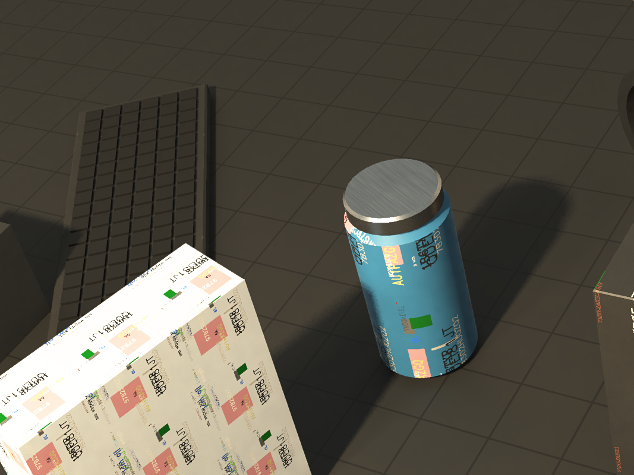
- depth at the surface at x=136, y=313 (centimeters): 81
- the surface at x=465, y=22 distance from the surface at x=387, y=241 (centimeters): 50
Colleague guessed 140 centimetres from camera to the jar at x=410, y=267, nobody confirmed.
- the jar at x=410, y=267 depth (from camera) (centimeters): 92
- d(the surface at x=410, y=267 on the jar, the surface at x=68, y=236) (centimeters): 39
